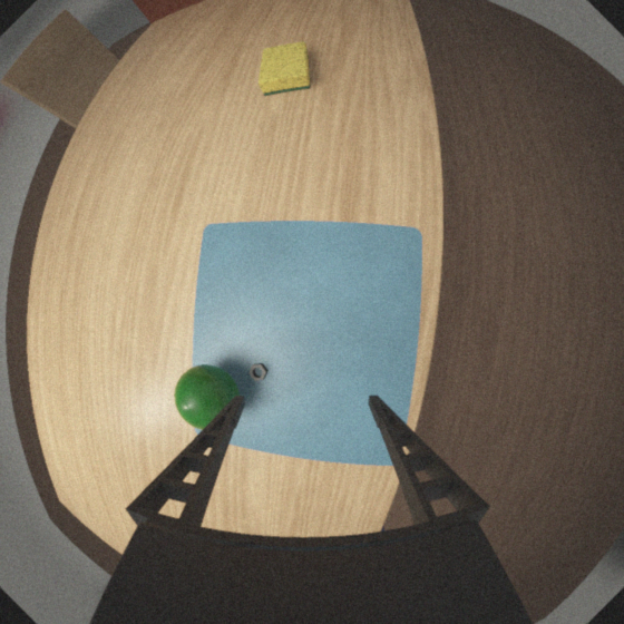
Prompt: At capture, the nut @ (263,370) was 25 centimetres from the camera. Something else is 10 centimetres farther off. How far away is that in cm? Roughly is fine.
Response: 35

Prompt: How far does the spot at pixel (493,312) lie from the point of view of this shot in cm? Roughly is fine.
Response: 105

